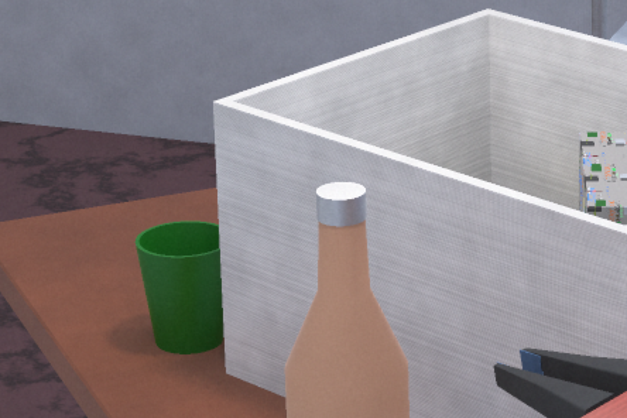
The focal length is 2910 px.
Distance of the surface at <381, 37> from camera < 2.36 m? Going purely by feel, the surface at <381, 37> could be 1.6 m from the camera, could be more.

no

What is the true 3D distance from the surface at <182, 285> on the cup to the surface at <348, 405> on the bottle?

around 0.5 m

